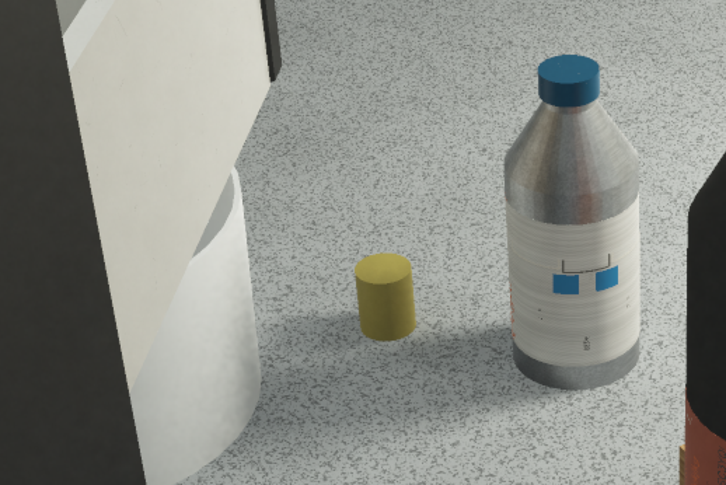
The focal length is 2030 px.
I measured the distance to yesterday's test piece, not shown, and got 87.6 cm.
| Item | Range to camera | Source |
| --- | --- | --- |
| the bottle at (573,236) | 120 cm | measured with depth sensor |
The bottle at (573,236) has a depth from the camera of 120 cm.
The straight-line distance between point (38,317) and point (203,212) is 22.2 cm.
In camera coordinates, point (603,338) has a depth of 124.2 cm.
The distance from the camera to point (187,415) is 120 cm.
